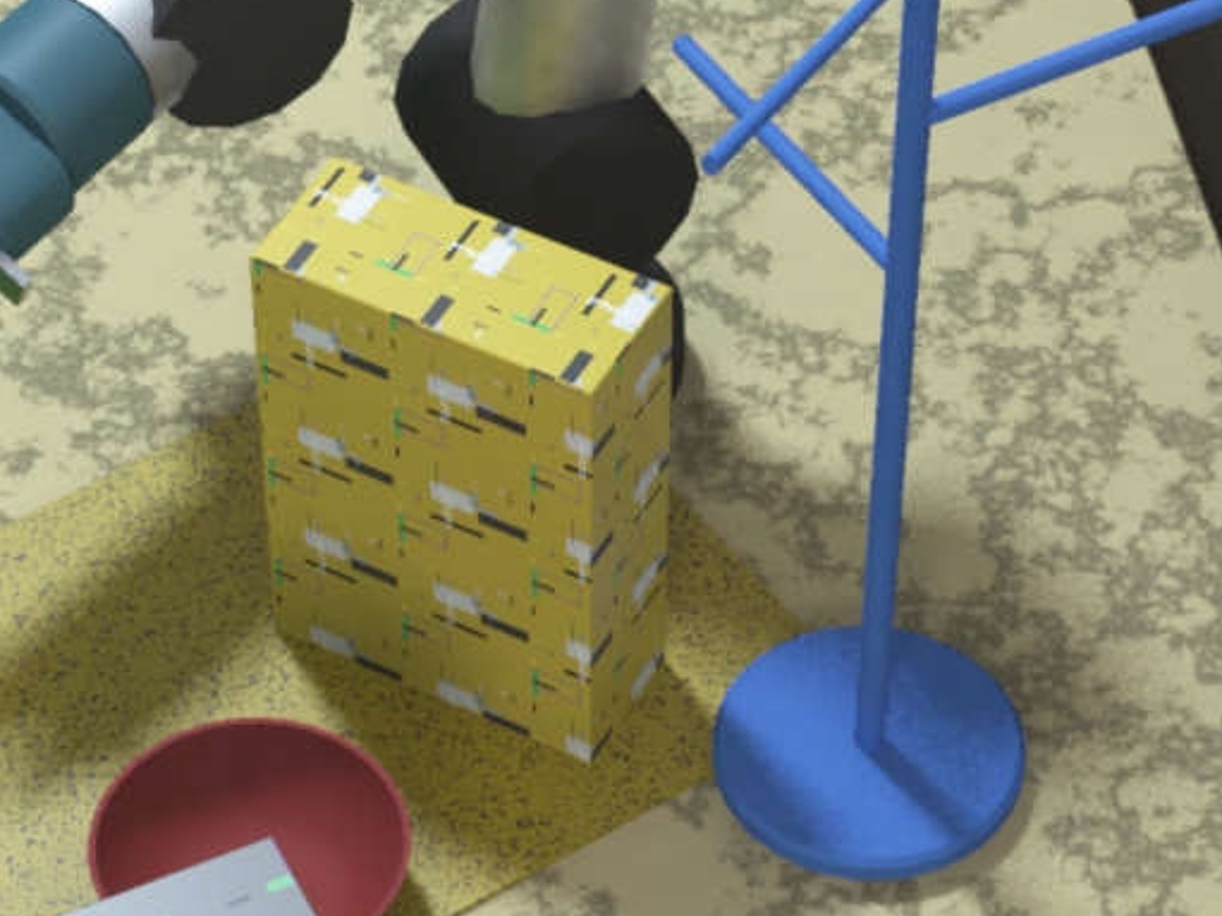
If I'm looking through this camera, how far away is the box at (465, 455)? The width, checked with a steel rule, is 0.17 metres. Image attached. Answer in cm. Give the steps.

True size = 17.0 cm (from the question)
Edge pixels: (258, 380), (665, 539)
Apparent size = sqrt((665 - 258)^2 + (539 - 380)^2) = 437 px
Focal length ≈ 4840 px
Distance from the camera = focal length * true size / apparent size = 4840 * 17.0 / 437 = 188.3 cm
